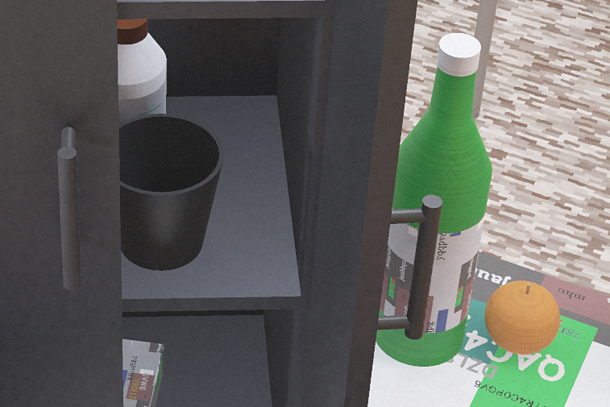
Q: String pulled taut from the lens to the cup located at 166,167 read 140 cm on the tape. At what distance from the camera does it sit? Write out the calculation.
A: Distance ≈ 140.0 cm (your figure)
So the depth is 140.0 cm.
